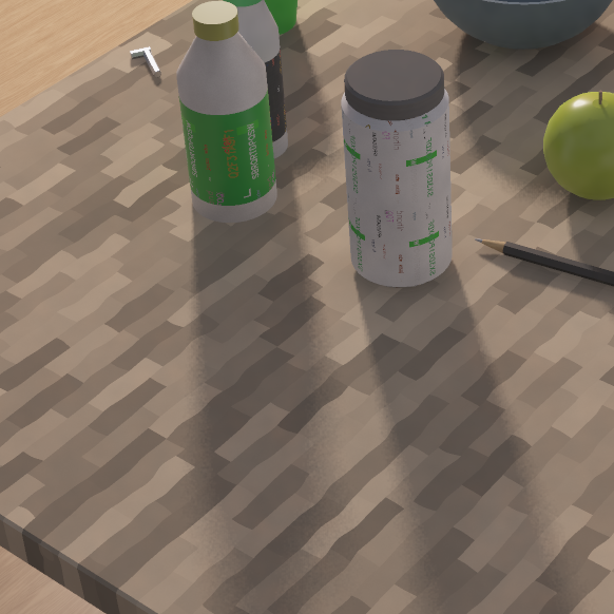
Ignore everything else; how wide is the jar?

67 millimeters

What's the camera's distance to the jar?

1172 millimeters

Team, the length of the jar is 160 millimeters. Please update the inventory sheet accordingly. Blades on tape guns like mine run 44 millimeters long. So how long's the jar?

160 millimeters

